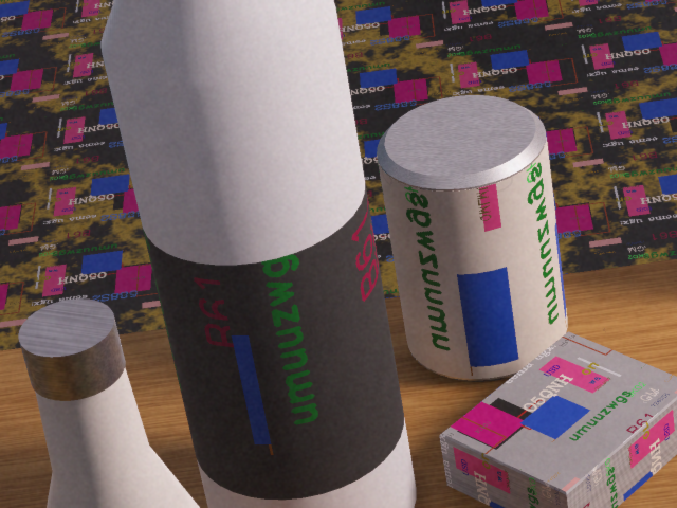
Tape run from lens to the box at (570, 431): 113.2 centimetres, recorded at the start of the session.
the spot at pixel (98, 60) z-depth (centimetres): 342
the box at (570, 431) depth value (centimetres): 113.2
